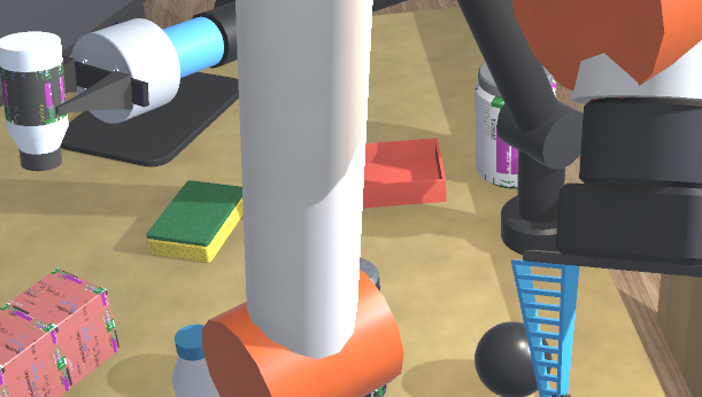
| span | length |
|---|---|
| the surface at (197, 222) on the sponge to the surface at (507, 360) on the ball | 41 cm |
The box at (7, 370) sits 106 cm from the camera.
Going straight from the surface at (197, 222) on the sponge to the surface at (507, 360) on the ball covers 41 cm.
